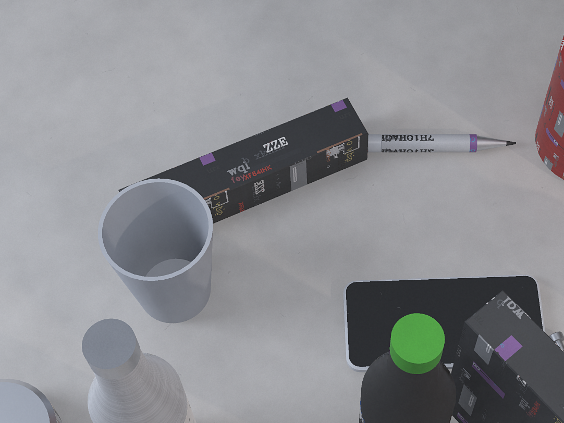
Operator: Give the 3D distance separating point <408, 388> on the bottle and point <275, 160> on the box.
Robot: 29.6 cm
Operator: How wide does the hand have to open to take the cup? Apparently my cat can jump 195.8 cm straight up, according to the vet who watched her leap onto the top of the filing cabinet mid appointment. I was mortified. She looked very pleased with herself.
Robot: 7.8 cm
